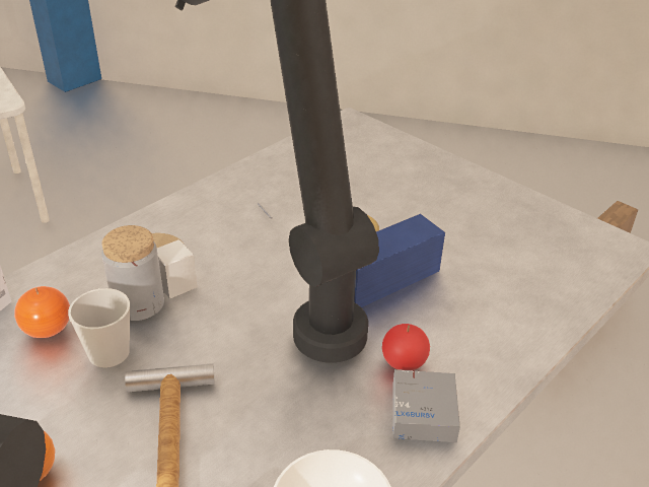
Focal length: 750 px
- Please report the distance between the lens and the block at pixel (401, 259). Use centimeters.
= 108.4
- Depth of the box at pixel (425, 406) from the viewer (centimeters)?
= 90.9
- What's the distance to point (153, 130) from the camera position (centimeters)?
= 323
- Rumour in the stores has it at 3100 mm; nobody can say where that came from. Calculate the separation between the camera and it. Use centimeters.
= 323
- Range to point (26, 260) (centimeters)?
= 251.6
